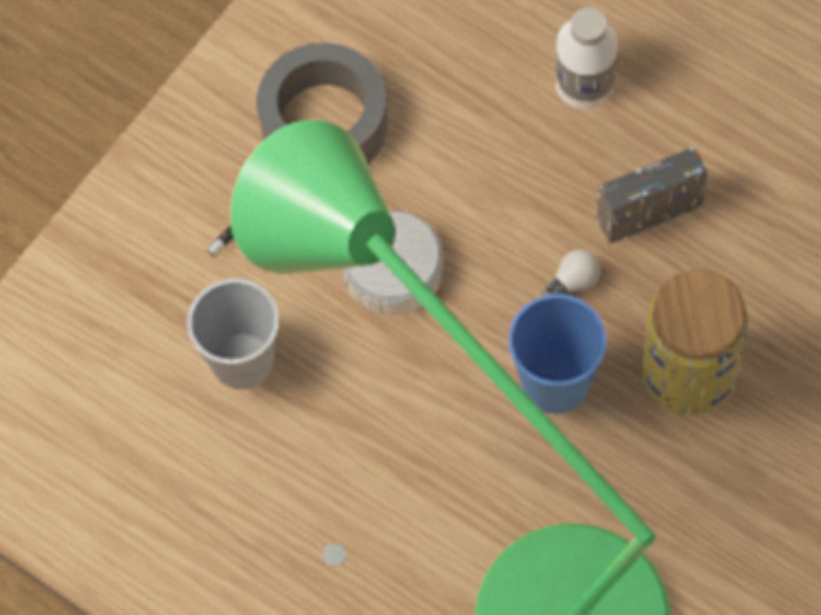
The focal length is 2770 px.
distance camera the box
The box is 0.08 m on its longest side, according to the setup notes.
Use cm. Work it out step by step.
Physical span = 8.0 cm (given)
Edges: (599, 217), (706, 172)
Apparent span = √((706 − 599)² + (217 − 172)²) = 116 px
Distance from the camera = focal length × physical span / apparent span = 2770 × 8.0 / 116 = 191.0 cm
